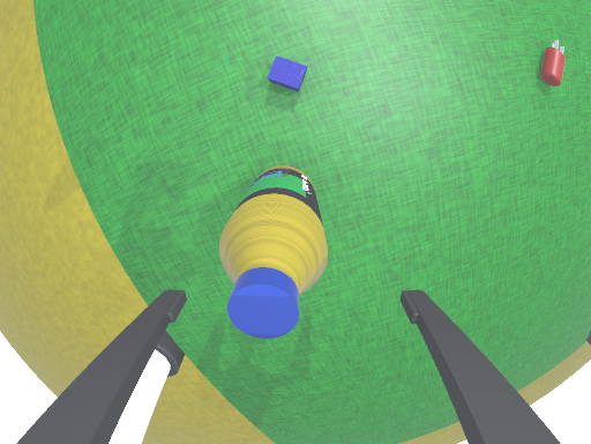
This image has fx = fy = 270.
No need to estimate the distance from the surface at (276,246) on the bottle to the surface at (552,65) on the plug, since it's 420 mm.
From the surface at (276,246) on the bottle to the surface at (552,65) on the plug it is 420 mm.
